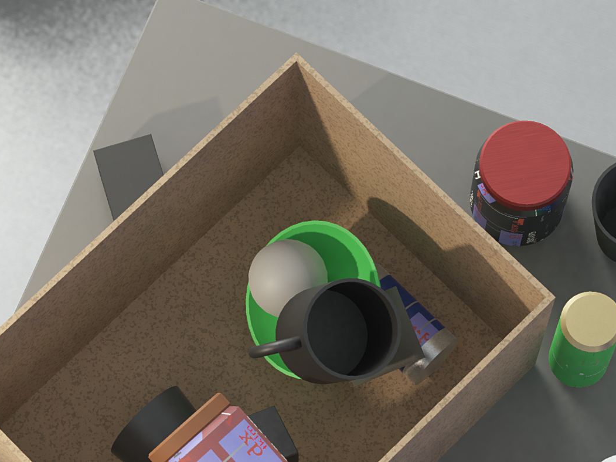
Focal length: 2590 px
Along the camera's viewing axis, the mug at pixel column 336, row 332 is 219 centimeters out.
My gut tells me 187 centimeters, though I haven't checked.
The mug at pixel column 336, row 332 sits 219 centimeters from the camera.
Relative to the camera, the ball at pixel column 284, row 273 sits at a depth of 222 centimeters.
